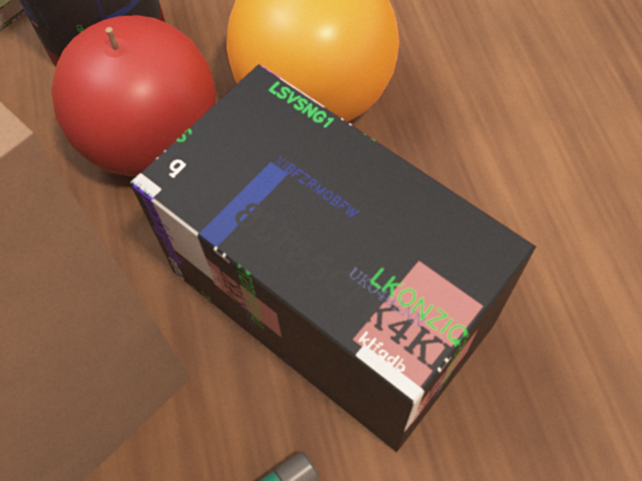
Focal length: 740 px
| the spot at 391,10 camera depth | 31.4 cm |
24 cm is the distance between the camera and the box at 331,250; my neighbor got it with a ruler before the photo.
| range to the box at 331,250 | 24 cm |
